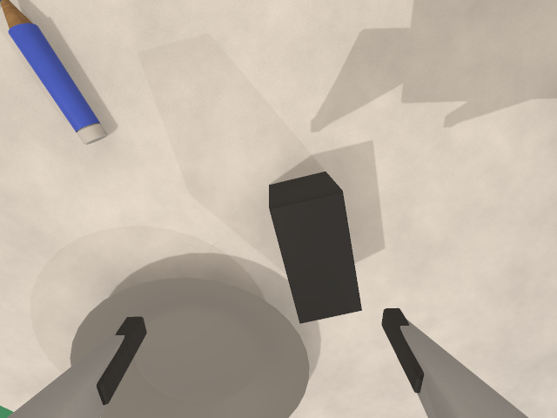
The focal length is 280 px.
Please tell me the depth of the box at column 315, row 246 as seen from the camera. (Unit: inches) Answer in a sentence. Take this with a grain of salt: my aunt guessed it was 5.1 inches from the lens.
The camera is 6.8 inches from the box at column 315, row 246.
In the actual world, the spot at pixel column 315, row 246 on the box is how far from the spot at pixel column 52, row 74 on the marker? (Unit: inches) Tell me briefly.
Just about 7.6 inches.
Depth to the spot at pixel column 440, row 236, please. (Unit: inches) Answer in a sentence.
The camera is 9.2 inches from the spot at pixel column 440, row 236.
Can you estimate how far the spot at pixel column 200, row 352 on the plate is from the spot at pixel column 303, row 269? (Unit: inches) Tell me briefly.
6.2 inches
